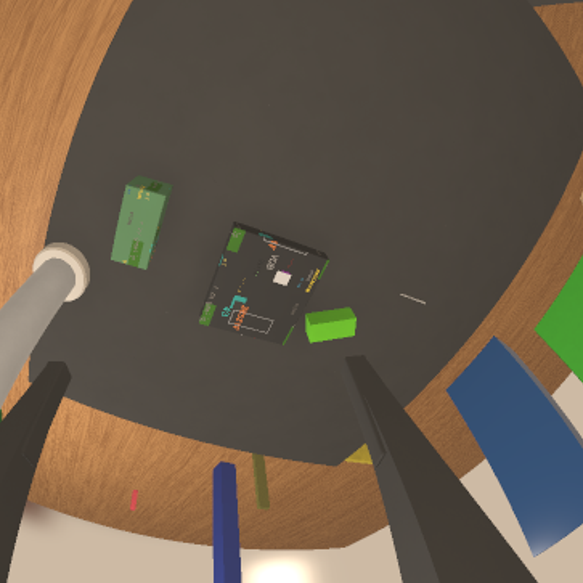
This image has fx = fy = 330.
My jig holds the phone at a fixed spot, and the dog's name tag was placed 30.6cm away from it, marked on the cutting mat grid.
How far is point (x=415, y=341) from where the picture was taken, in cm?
59.6cm

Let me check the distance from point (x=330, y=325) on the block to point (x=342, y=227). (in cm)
14.7cm

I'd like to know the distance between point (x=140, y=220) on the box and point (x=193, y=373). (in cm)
30.3cm

